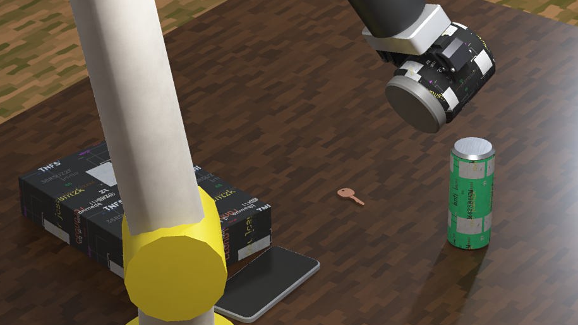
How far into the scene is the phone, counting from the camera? Maybe 2.23 m.
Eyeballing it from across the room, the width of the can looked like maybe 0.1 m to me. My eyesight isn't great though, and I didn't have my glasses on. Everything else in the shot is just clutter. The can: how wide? It measures about 0.05 m.
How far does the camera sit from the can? That's 2.25 m.
